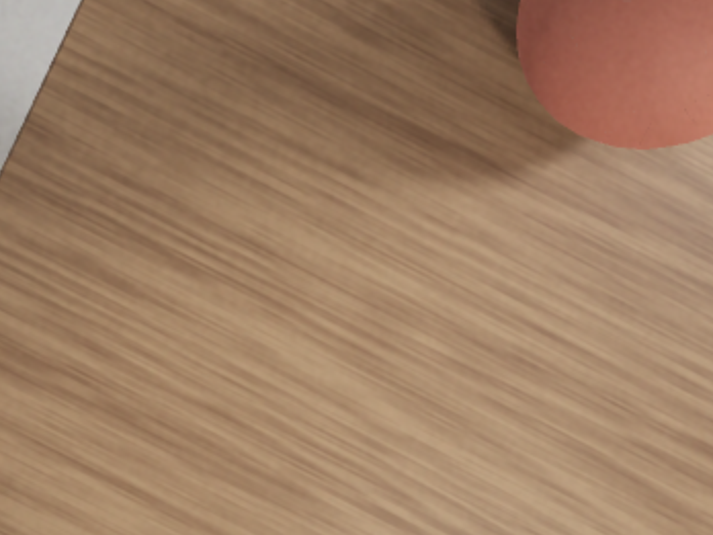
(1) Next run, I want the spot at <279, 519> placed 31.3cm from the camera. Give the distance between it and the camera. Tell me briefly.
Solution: Approximately 22.8cm.
